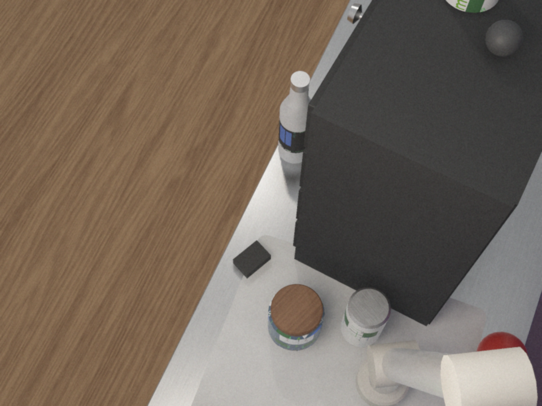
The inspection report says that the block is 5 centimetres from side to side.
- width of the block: 5 centimetres.
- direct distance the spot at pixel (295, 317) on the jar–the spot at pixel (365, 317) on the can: 9.5 centimetres.
